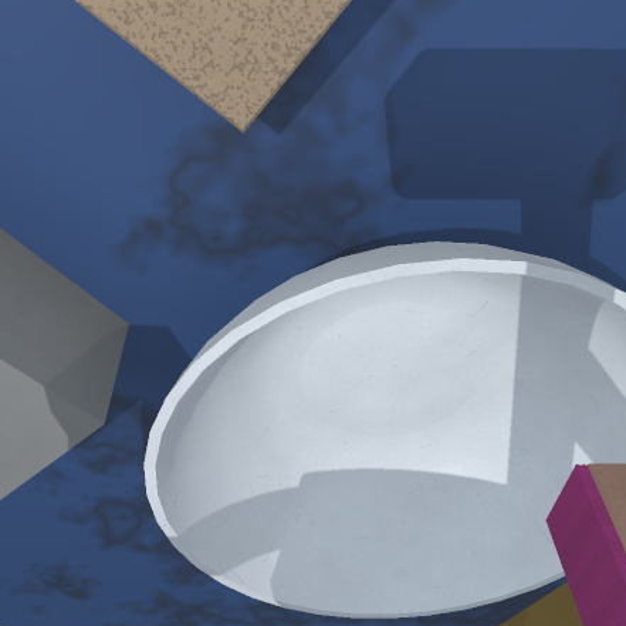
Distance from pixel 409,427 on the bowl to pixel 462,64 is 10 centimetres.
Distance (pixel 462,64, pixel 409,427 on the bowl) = 10 centimetres
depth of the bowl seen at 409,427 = 19 centimetres
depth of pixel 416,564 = 19 centimetres
